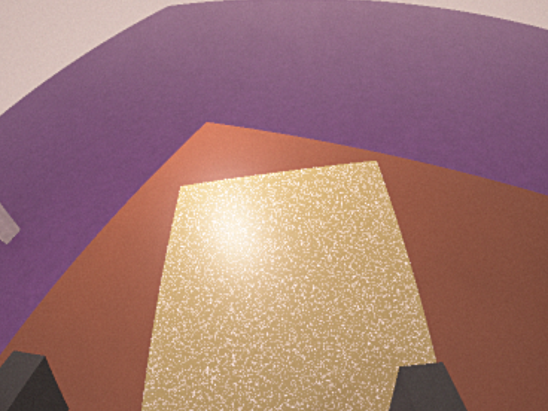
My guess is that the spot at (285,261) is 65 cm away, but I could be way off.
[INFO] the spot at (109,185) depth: 209.8 cm.
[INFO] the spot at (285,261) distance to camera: 44.1 cm.
